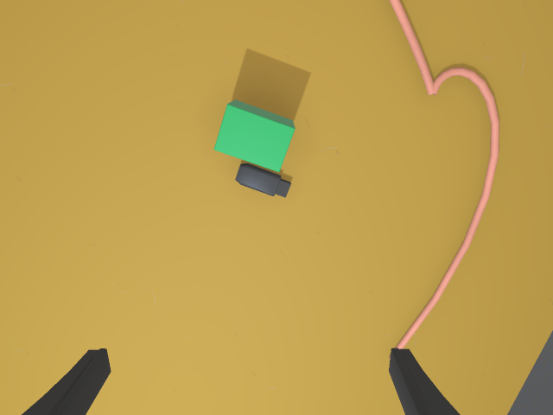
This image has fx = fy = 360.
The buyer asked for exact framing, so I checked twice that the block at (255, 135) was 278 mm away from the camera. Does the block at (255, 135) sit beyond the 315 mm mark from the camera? no
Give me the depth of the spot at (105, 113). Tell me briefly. The camera is separated from the spot at (105, 113) by 328 mm.
